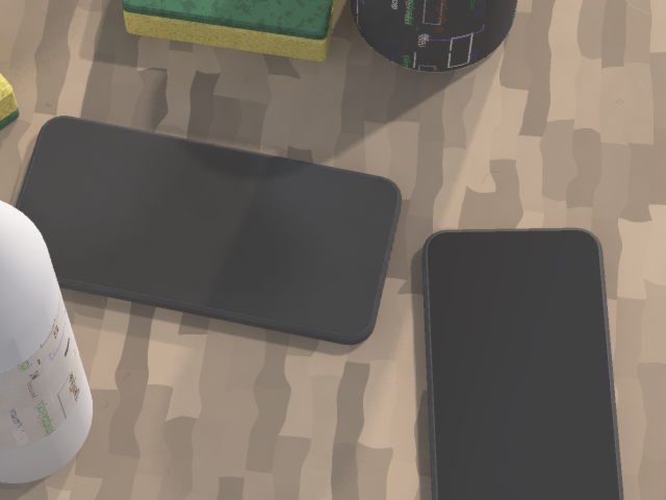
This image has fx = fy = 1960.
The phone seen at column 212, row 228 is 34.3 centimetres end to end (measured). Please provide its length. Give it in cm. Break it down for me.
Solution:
Real size = 34.3 cm, as given
No estimate is needed, so the answer is 34.3 cm.
